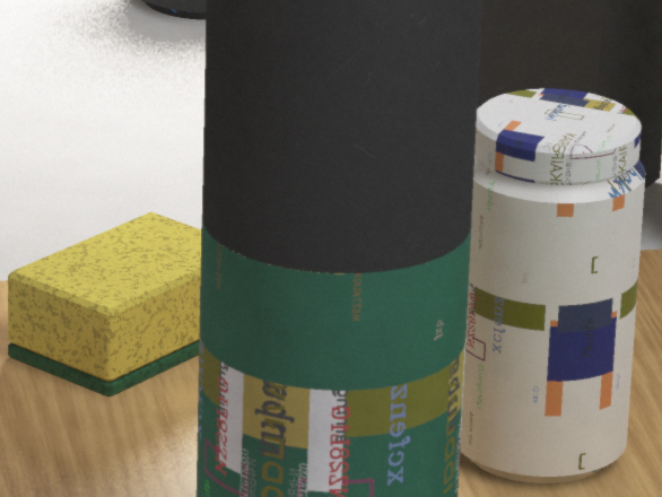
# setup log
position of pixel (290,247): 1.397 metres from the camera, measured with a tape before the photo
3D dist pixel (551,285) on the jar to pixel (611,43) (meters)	0.305
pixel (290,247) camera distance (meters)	1.397
